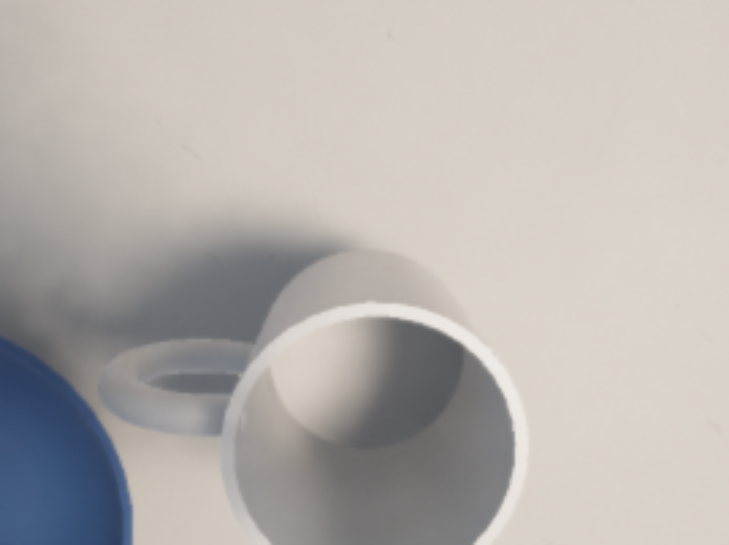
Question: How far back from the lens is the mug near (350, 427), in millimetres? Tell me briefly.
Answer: I'd estimate 319 mm.

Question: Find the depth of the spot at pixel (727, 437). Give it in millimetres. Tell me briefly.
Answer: The depth is 326 mm.

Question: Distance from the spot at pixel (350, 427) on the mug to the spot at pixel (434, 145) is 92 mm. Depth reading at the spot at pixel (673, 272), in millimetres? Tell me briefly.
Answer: The depth is 300 mm.

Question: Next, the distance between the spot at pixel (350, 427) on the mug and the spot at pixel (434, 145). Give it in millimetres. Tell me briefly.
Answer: 92 mm

